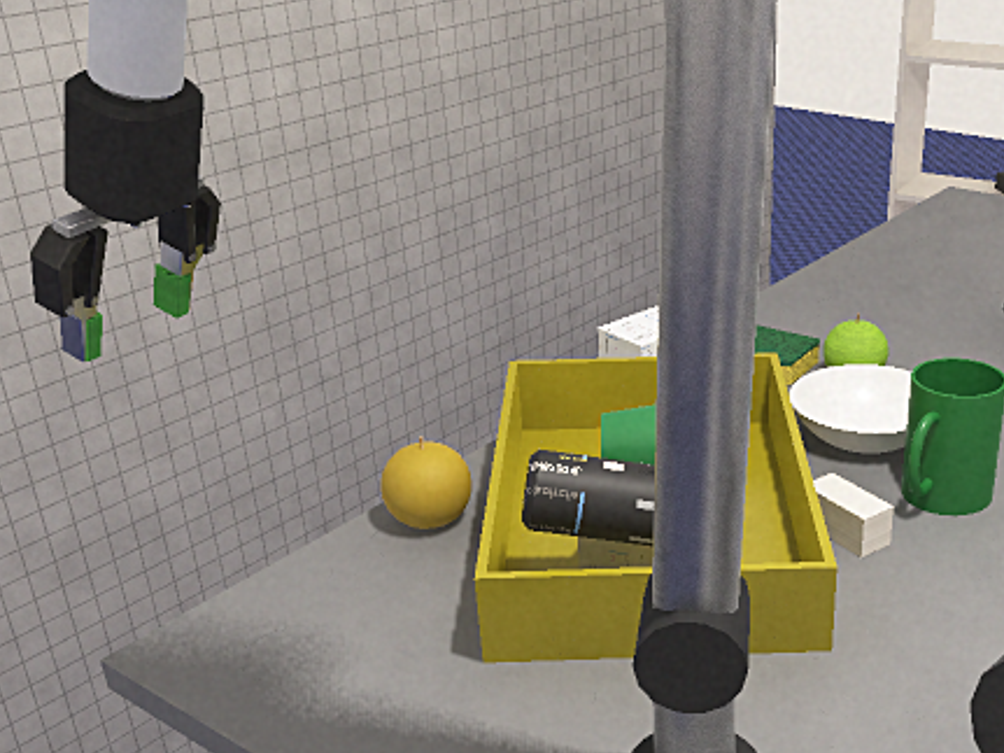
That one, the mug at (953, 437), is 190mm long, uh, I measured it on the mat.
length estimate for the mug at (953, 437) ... 190mm
